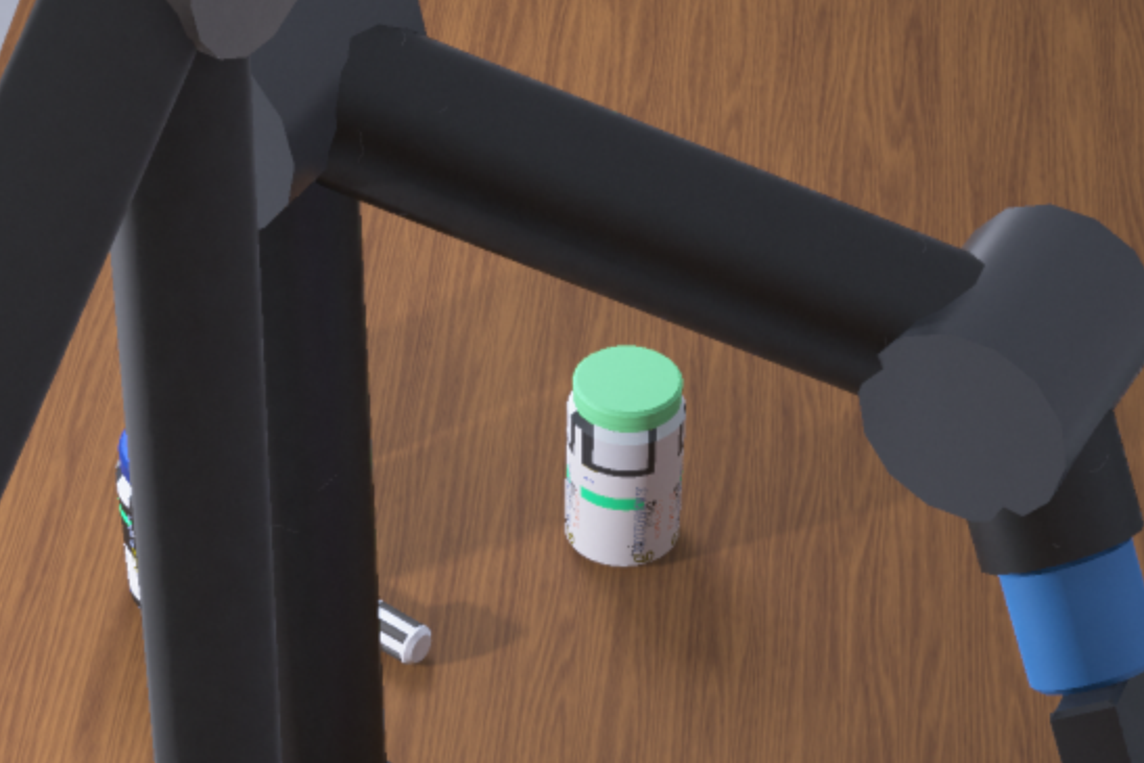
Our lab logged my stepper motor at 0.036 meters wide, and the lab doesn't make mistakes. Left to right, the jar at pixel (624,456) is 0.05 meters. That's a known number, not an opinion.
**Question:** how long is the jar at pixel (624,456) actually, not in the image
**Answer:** 0.1 meters.

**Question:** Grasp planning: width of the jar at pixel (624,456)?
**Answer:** 0.05 meters.

